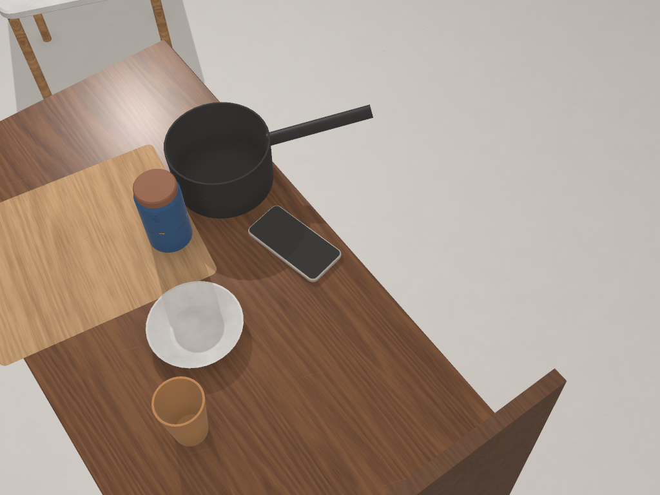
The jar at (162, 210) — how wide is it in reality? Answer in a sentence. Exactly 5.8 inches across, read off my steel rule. The true width of the jar at (162, 210) is 5.8 inches.
